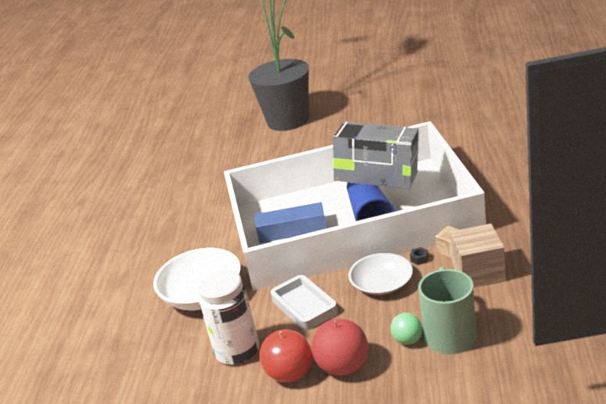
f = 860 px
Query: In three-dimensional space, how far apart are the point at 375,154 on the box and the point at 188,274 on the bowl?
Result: 0.359 m
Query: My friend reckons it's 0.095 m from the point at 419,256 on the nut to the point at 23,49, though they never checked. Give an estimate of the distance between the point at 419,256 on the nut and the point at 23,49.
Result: 1.62 m
